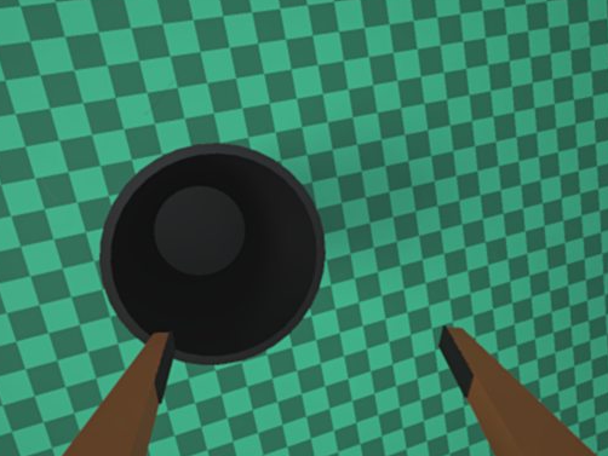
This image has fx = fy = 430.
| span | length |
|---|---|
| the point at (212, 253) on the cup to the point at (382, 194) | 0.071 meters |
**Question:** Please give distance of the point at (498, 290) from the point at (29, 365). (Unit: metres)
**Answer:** 0.19

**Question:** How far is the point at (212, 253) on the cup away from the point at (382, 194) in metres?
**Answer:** 0.071

